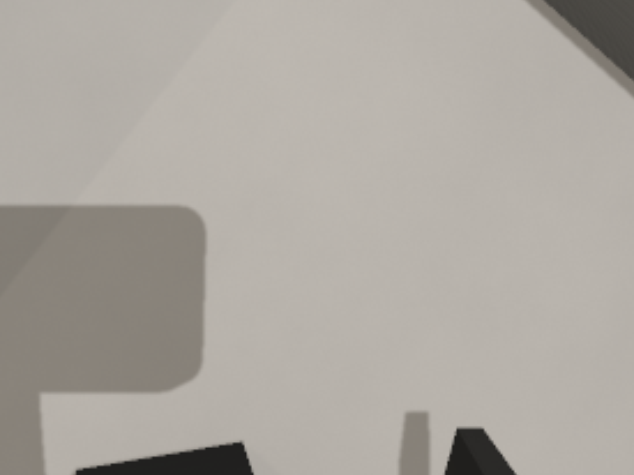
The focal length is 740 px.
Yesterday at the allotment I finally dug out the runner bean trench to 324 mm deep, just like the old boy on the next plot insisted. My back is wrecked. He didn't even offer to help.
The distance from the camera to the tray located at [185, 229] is 172 mm.
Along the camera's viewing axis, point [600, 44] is 188 mm out.
